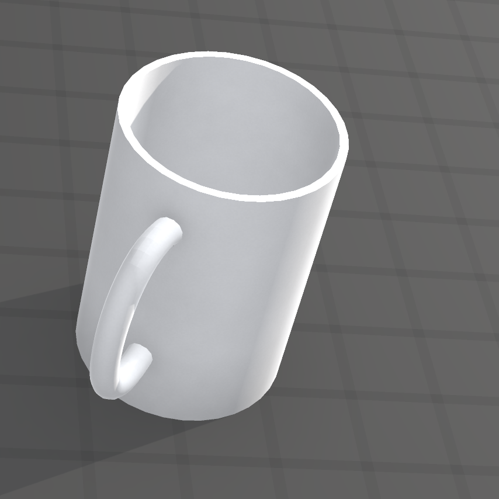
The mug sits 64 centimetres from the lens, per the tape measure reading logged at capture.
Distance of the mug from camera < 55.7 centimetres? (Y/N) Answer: N
